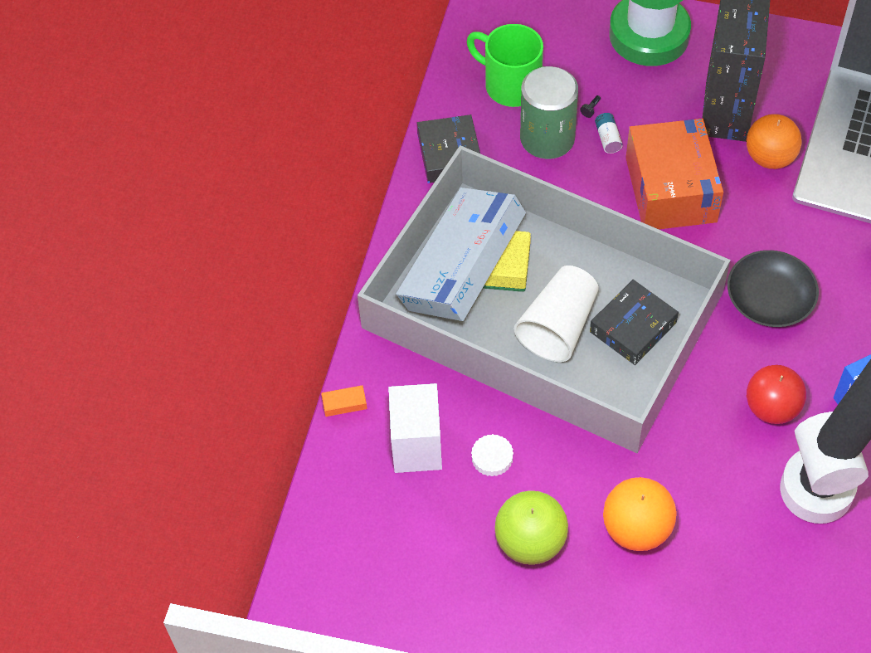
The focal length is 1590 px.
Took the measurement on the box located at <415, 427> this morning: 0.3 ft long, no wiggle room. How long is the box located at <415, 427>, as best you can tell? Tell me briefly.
0.3 ft.
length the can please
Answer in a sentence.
It's 0.4 ft long.
